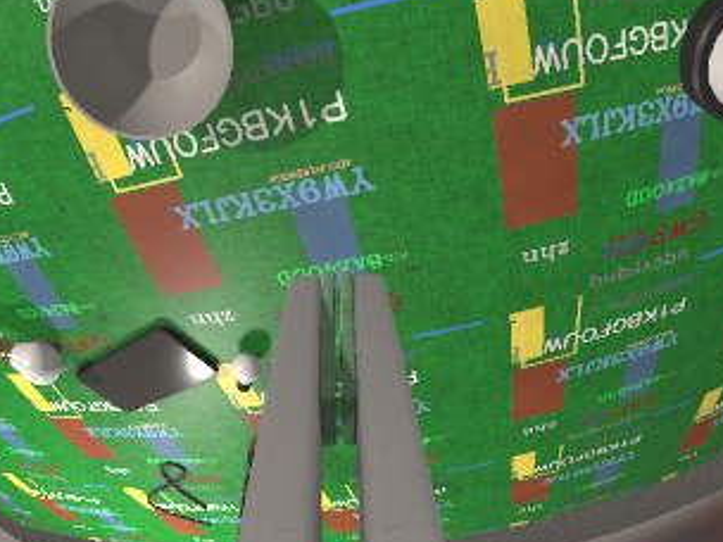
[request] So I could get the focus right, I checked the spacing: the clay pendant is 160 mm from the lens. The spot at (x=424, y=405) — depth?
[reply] 499 mm.
